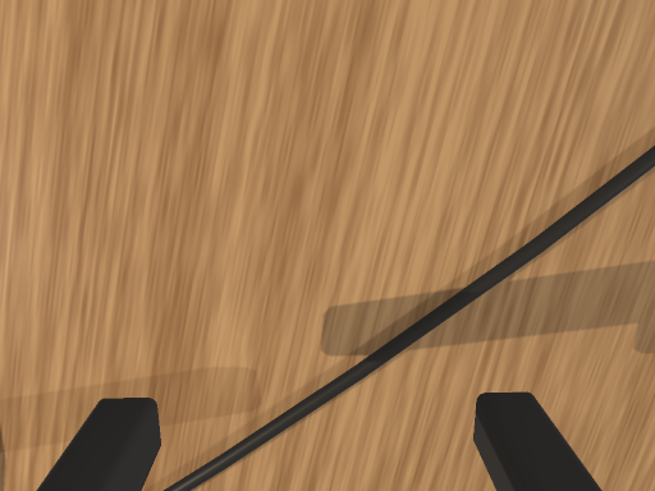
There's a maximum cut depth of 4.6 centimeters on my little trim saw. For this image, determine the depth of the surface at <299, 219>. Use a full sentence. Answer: The scene depth at the surface at <299, 219> is 11.6 centimeters.
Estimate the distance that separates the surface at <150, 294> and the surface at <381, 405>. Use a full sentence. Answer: A string stretched from the surface at <150, 294> to the surface at <381, 405> would measure 6 centimeters.
